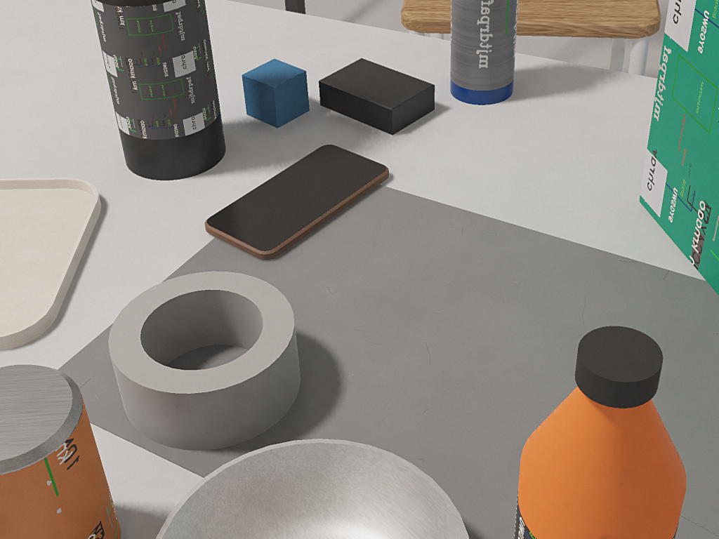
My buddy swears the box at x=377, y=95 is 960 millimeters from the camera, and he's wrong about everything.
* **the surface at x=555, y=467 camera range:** 386 millimeters
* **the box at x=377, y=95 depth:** 906 millimeters
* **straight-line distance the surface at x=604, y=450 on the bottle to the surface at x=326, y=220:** 450 millimeters
